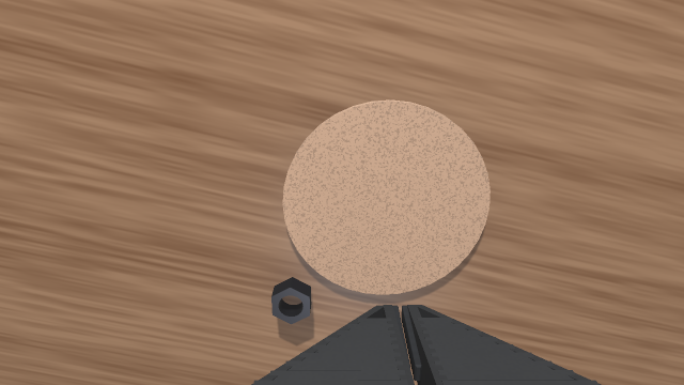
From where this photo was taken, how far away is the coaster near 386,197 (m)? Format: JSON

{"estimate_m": 0.201}

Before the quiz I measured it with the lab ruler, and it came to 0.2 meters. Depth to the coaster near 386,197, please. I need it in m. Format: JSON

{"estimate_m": 0.2}

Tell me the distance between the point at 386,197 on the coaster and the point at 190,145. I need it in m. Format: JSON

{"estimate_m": 0.094}

